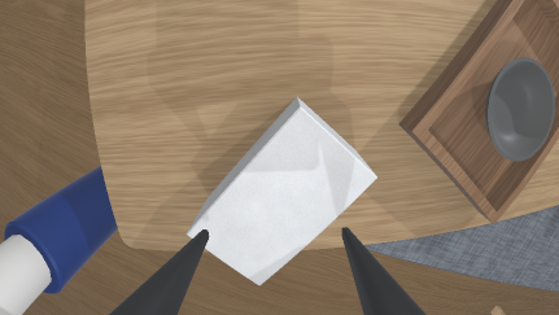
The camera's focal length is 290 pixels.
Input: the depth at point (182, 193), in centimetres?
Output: 20.1 centimetres.
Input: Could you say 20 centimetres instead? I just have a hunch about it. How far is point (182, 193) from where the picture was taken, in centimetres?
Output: 20.1 centimetres.
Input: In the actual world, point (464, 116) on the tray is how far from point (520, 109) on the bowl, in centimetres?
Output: 5.5 centimetres.
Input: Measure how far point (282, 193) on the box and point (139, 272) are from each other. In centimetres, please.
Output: 152.9 centimetres.
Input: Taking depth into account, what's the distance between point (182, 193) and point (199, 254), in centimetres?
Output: 8.8 centimetres.
